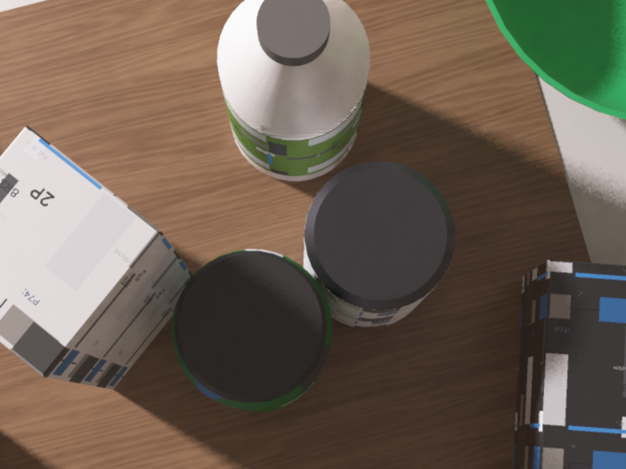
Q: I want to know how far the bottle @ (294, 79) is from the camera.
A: The depth is 0.579 metres.
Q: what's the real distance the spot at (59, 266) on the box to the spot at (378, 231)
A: About 0.147 metres apart.
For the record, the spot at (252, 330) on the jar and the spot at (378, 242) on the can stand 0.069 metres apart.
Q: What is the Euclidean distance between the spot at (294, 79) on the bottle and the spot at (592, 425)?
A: It comes to 0.212 metres.
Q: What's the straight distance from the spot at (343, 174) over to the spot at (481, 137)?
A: I get 0.148 metres.
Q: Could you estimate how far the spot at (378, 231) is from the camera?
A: The depth is 0.599 metres.
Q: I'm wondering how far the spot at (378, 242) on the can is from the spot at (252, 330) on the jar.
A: 0.069 metres, as you mentioned.
